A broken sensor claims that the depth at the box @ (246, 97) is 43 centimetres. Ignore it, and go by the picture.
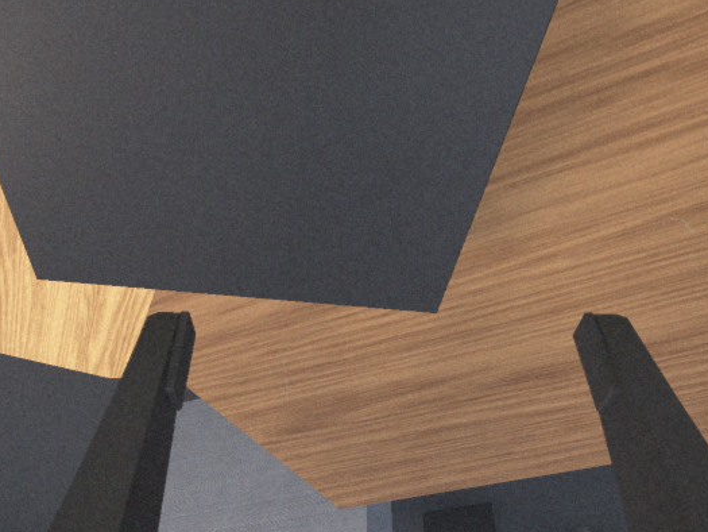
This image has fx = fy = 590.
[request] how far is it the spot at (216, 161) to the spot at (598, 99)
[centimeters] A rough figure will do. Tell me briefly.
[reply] About 16 centimetres.
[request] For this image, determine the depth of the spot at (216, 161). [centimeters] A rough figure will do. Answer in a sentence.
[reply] It's 22 centimetres away.
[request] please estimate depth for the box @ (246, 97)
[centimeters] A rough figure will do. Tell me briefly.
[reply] 20 centimetres, roughly.
